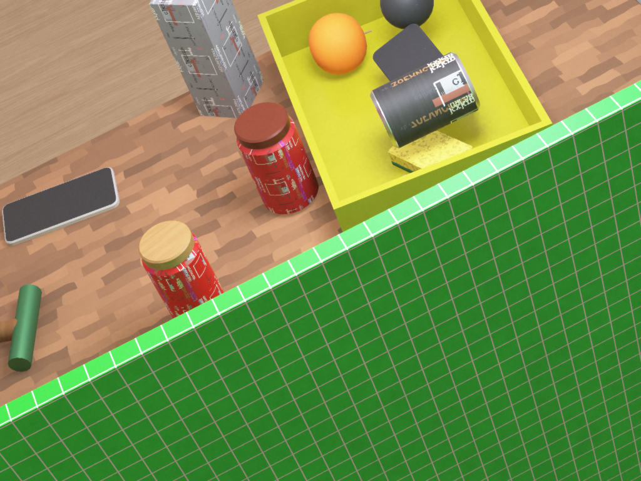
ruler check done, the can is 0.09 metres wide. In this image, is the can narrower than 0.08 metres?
no
